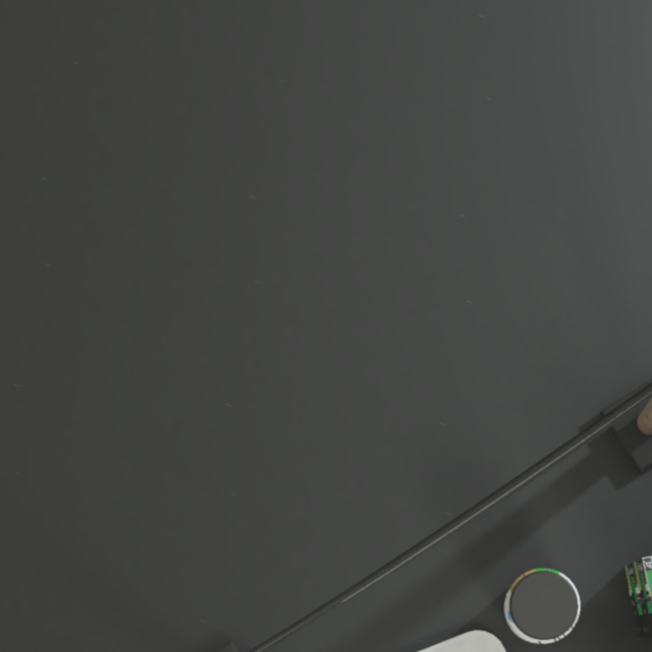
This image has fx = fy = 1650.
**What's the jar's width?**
About 0.06 meters.

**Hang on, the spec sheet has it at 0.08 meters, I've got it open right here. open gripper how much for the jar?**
0.08 meters.

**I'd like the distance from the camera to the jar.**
About 1.75 meters.

